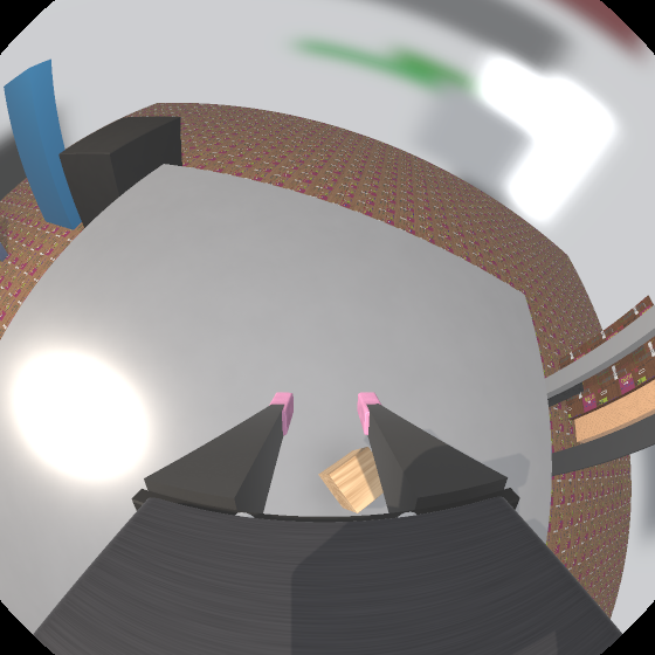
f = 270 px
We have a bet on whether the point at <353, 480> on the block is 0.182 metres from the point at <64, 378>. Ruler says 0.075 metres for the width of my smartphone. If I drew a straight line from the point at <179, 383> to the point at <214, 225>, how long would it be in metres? 0.234
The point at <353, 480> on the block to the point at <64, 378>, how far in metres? 0.31
